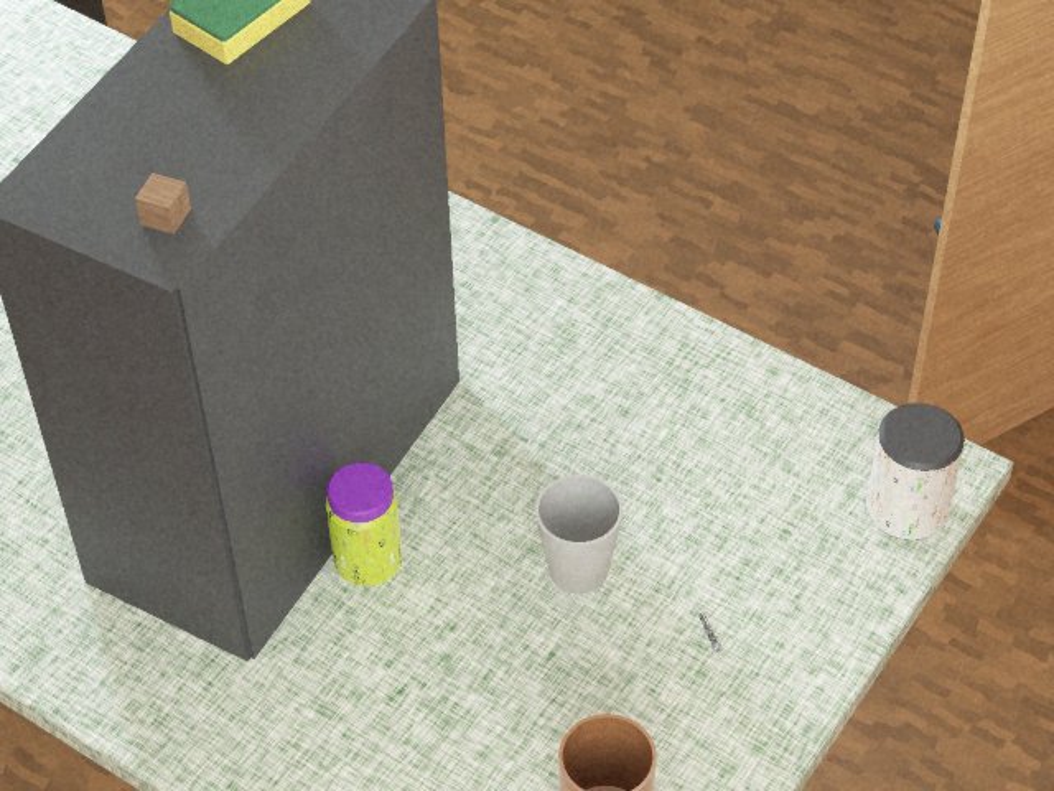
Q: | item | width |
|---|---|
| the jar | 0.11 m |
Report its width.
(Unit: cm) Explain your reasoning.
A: Real span = 11.0 cm (from the question)
So the width is 11.0 cm.
